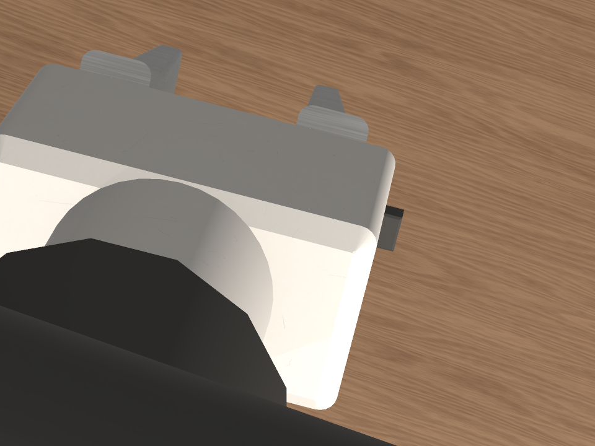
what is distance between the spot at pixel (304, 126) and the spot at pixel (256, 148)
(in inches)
Approx. 1.2 in.

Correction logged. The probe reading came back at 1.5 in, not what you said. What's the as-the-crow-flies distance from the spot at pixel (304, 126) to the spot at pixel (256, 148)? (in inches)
1.5 in.

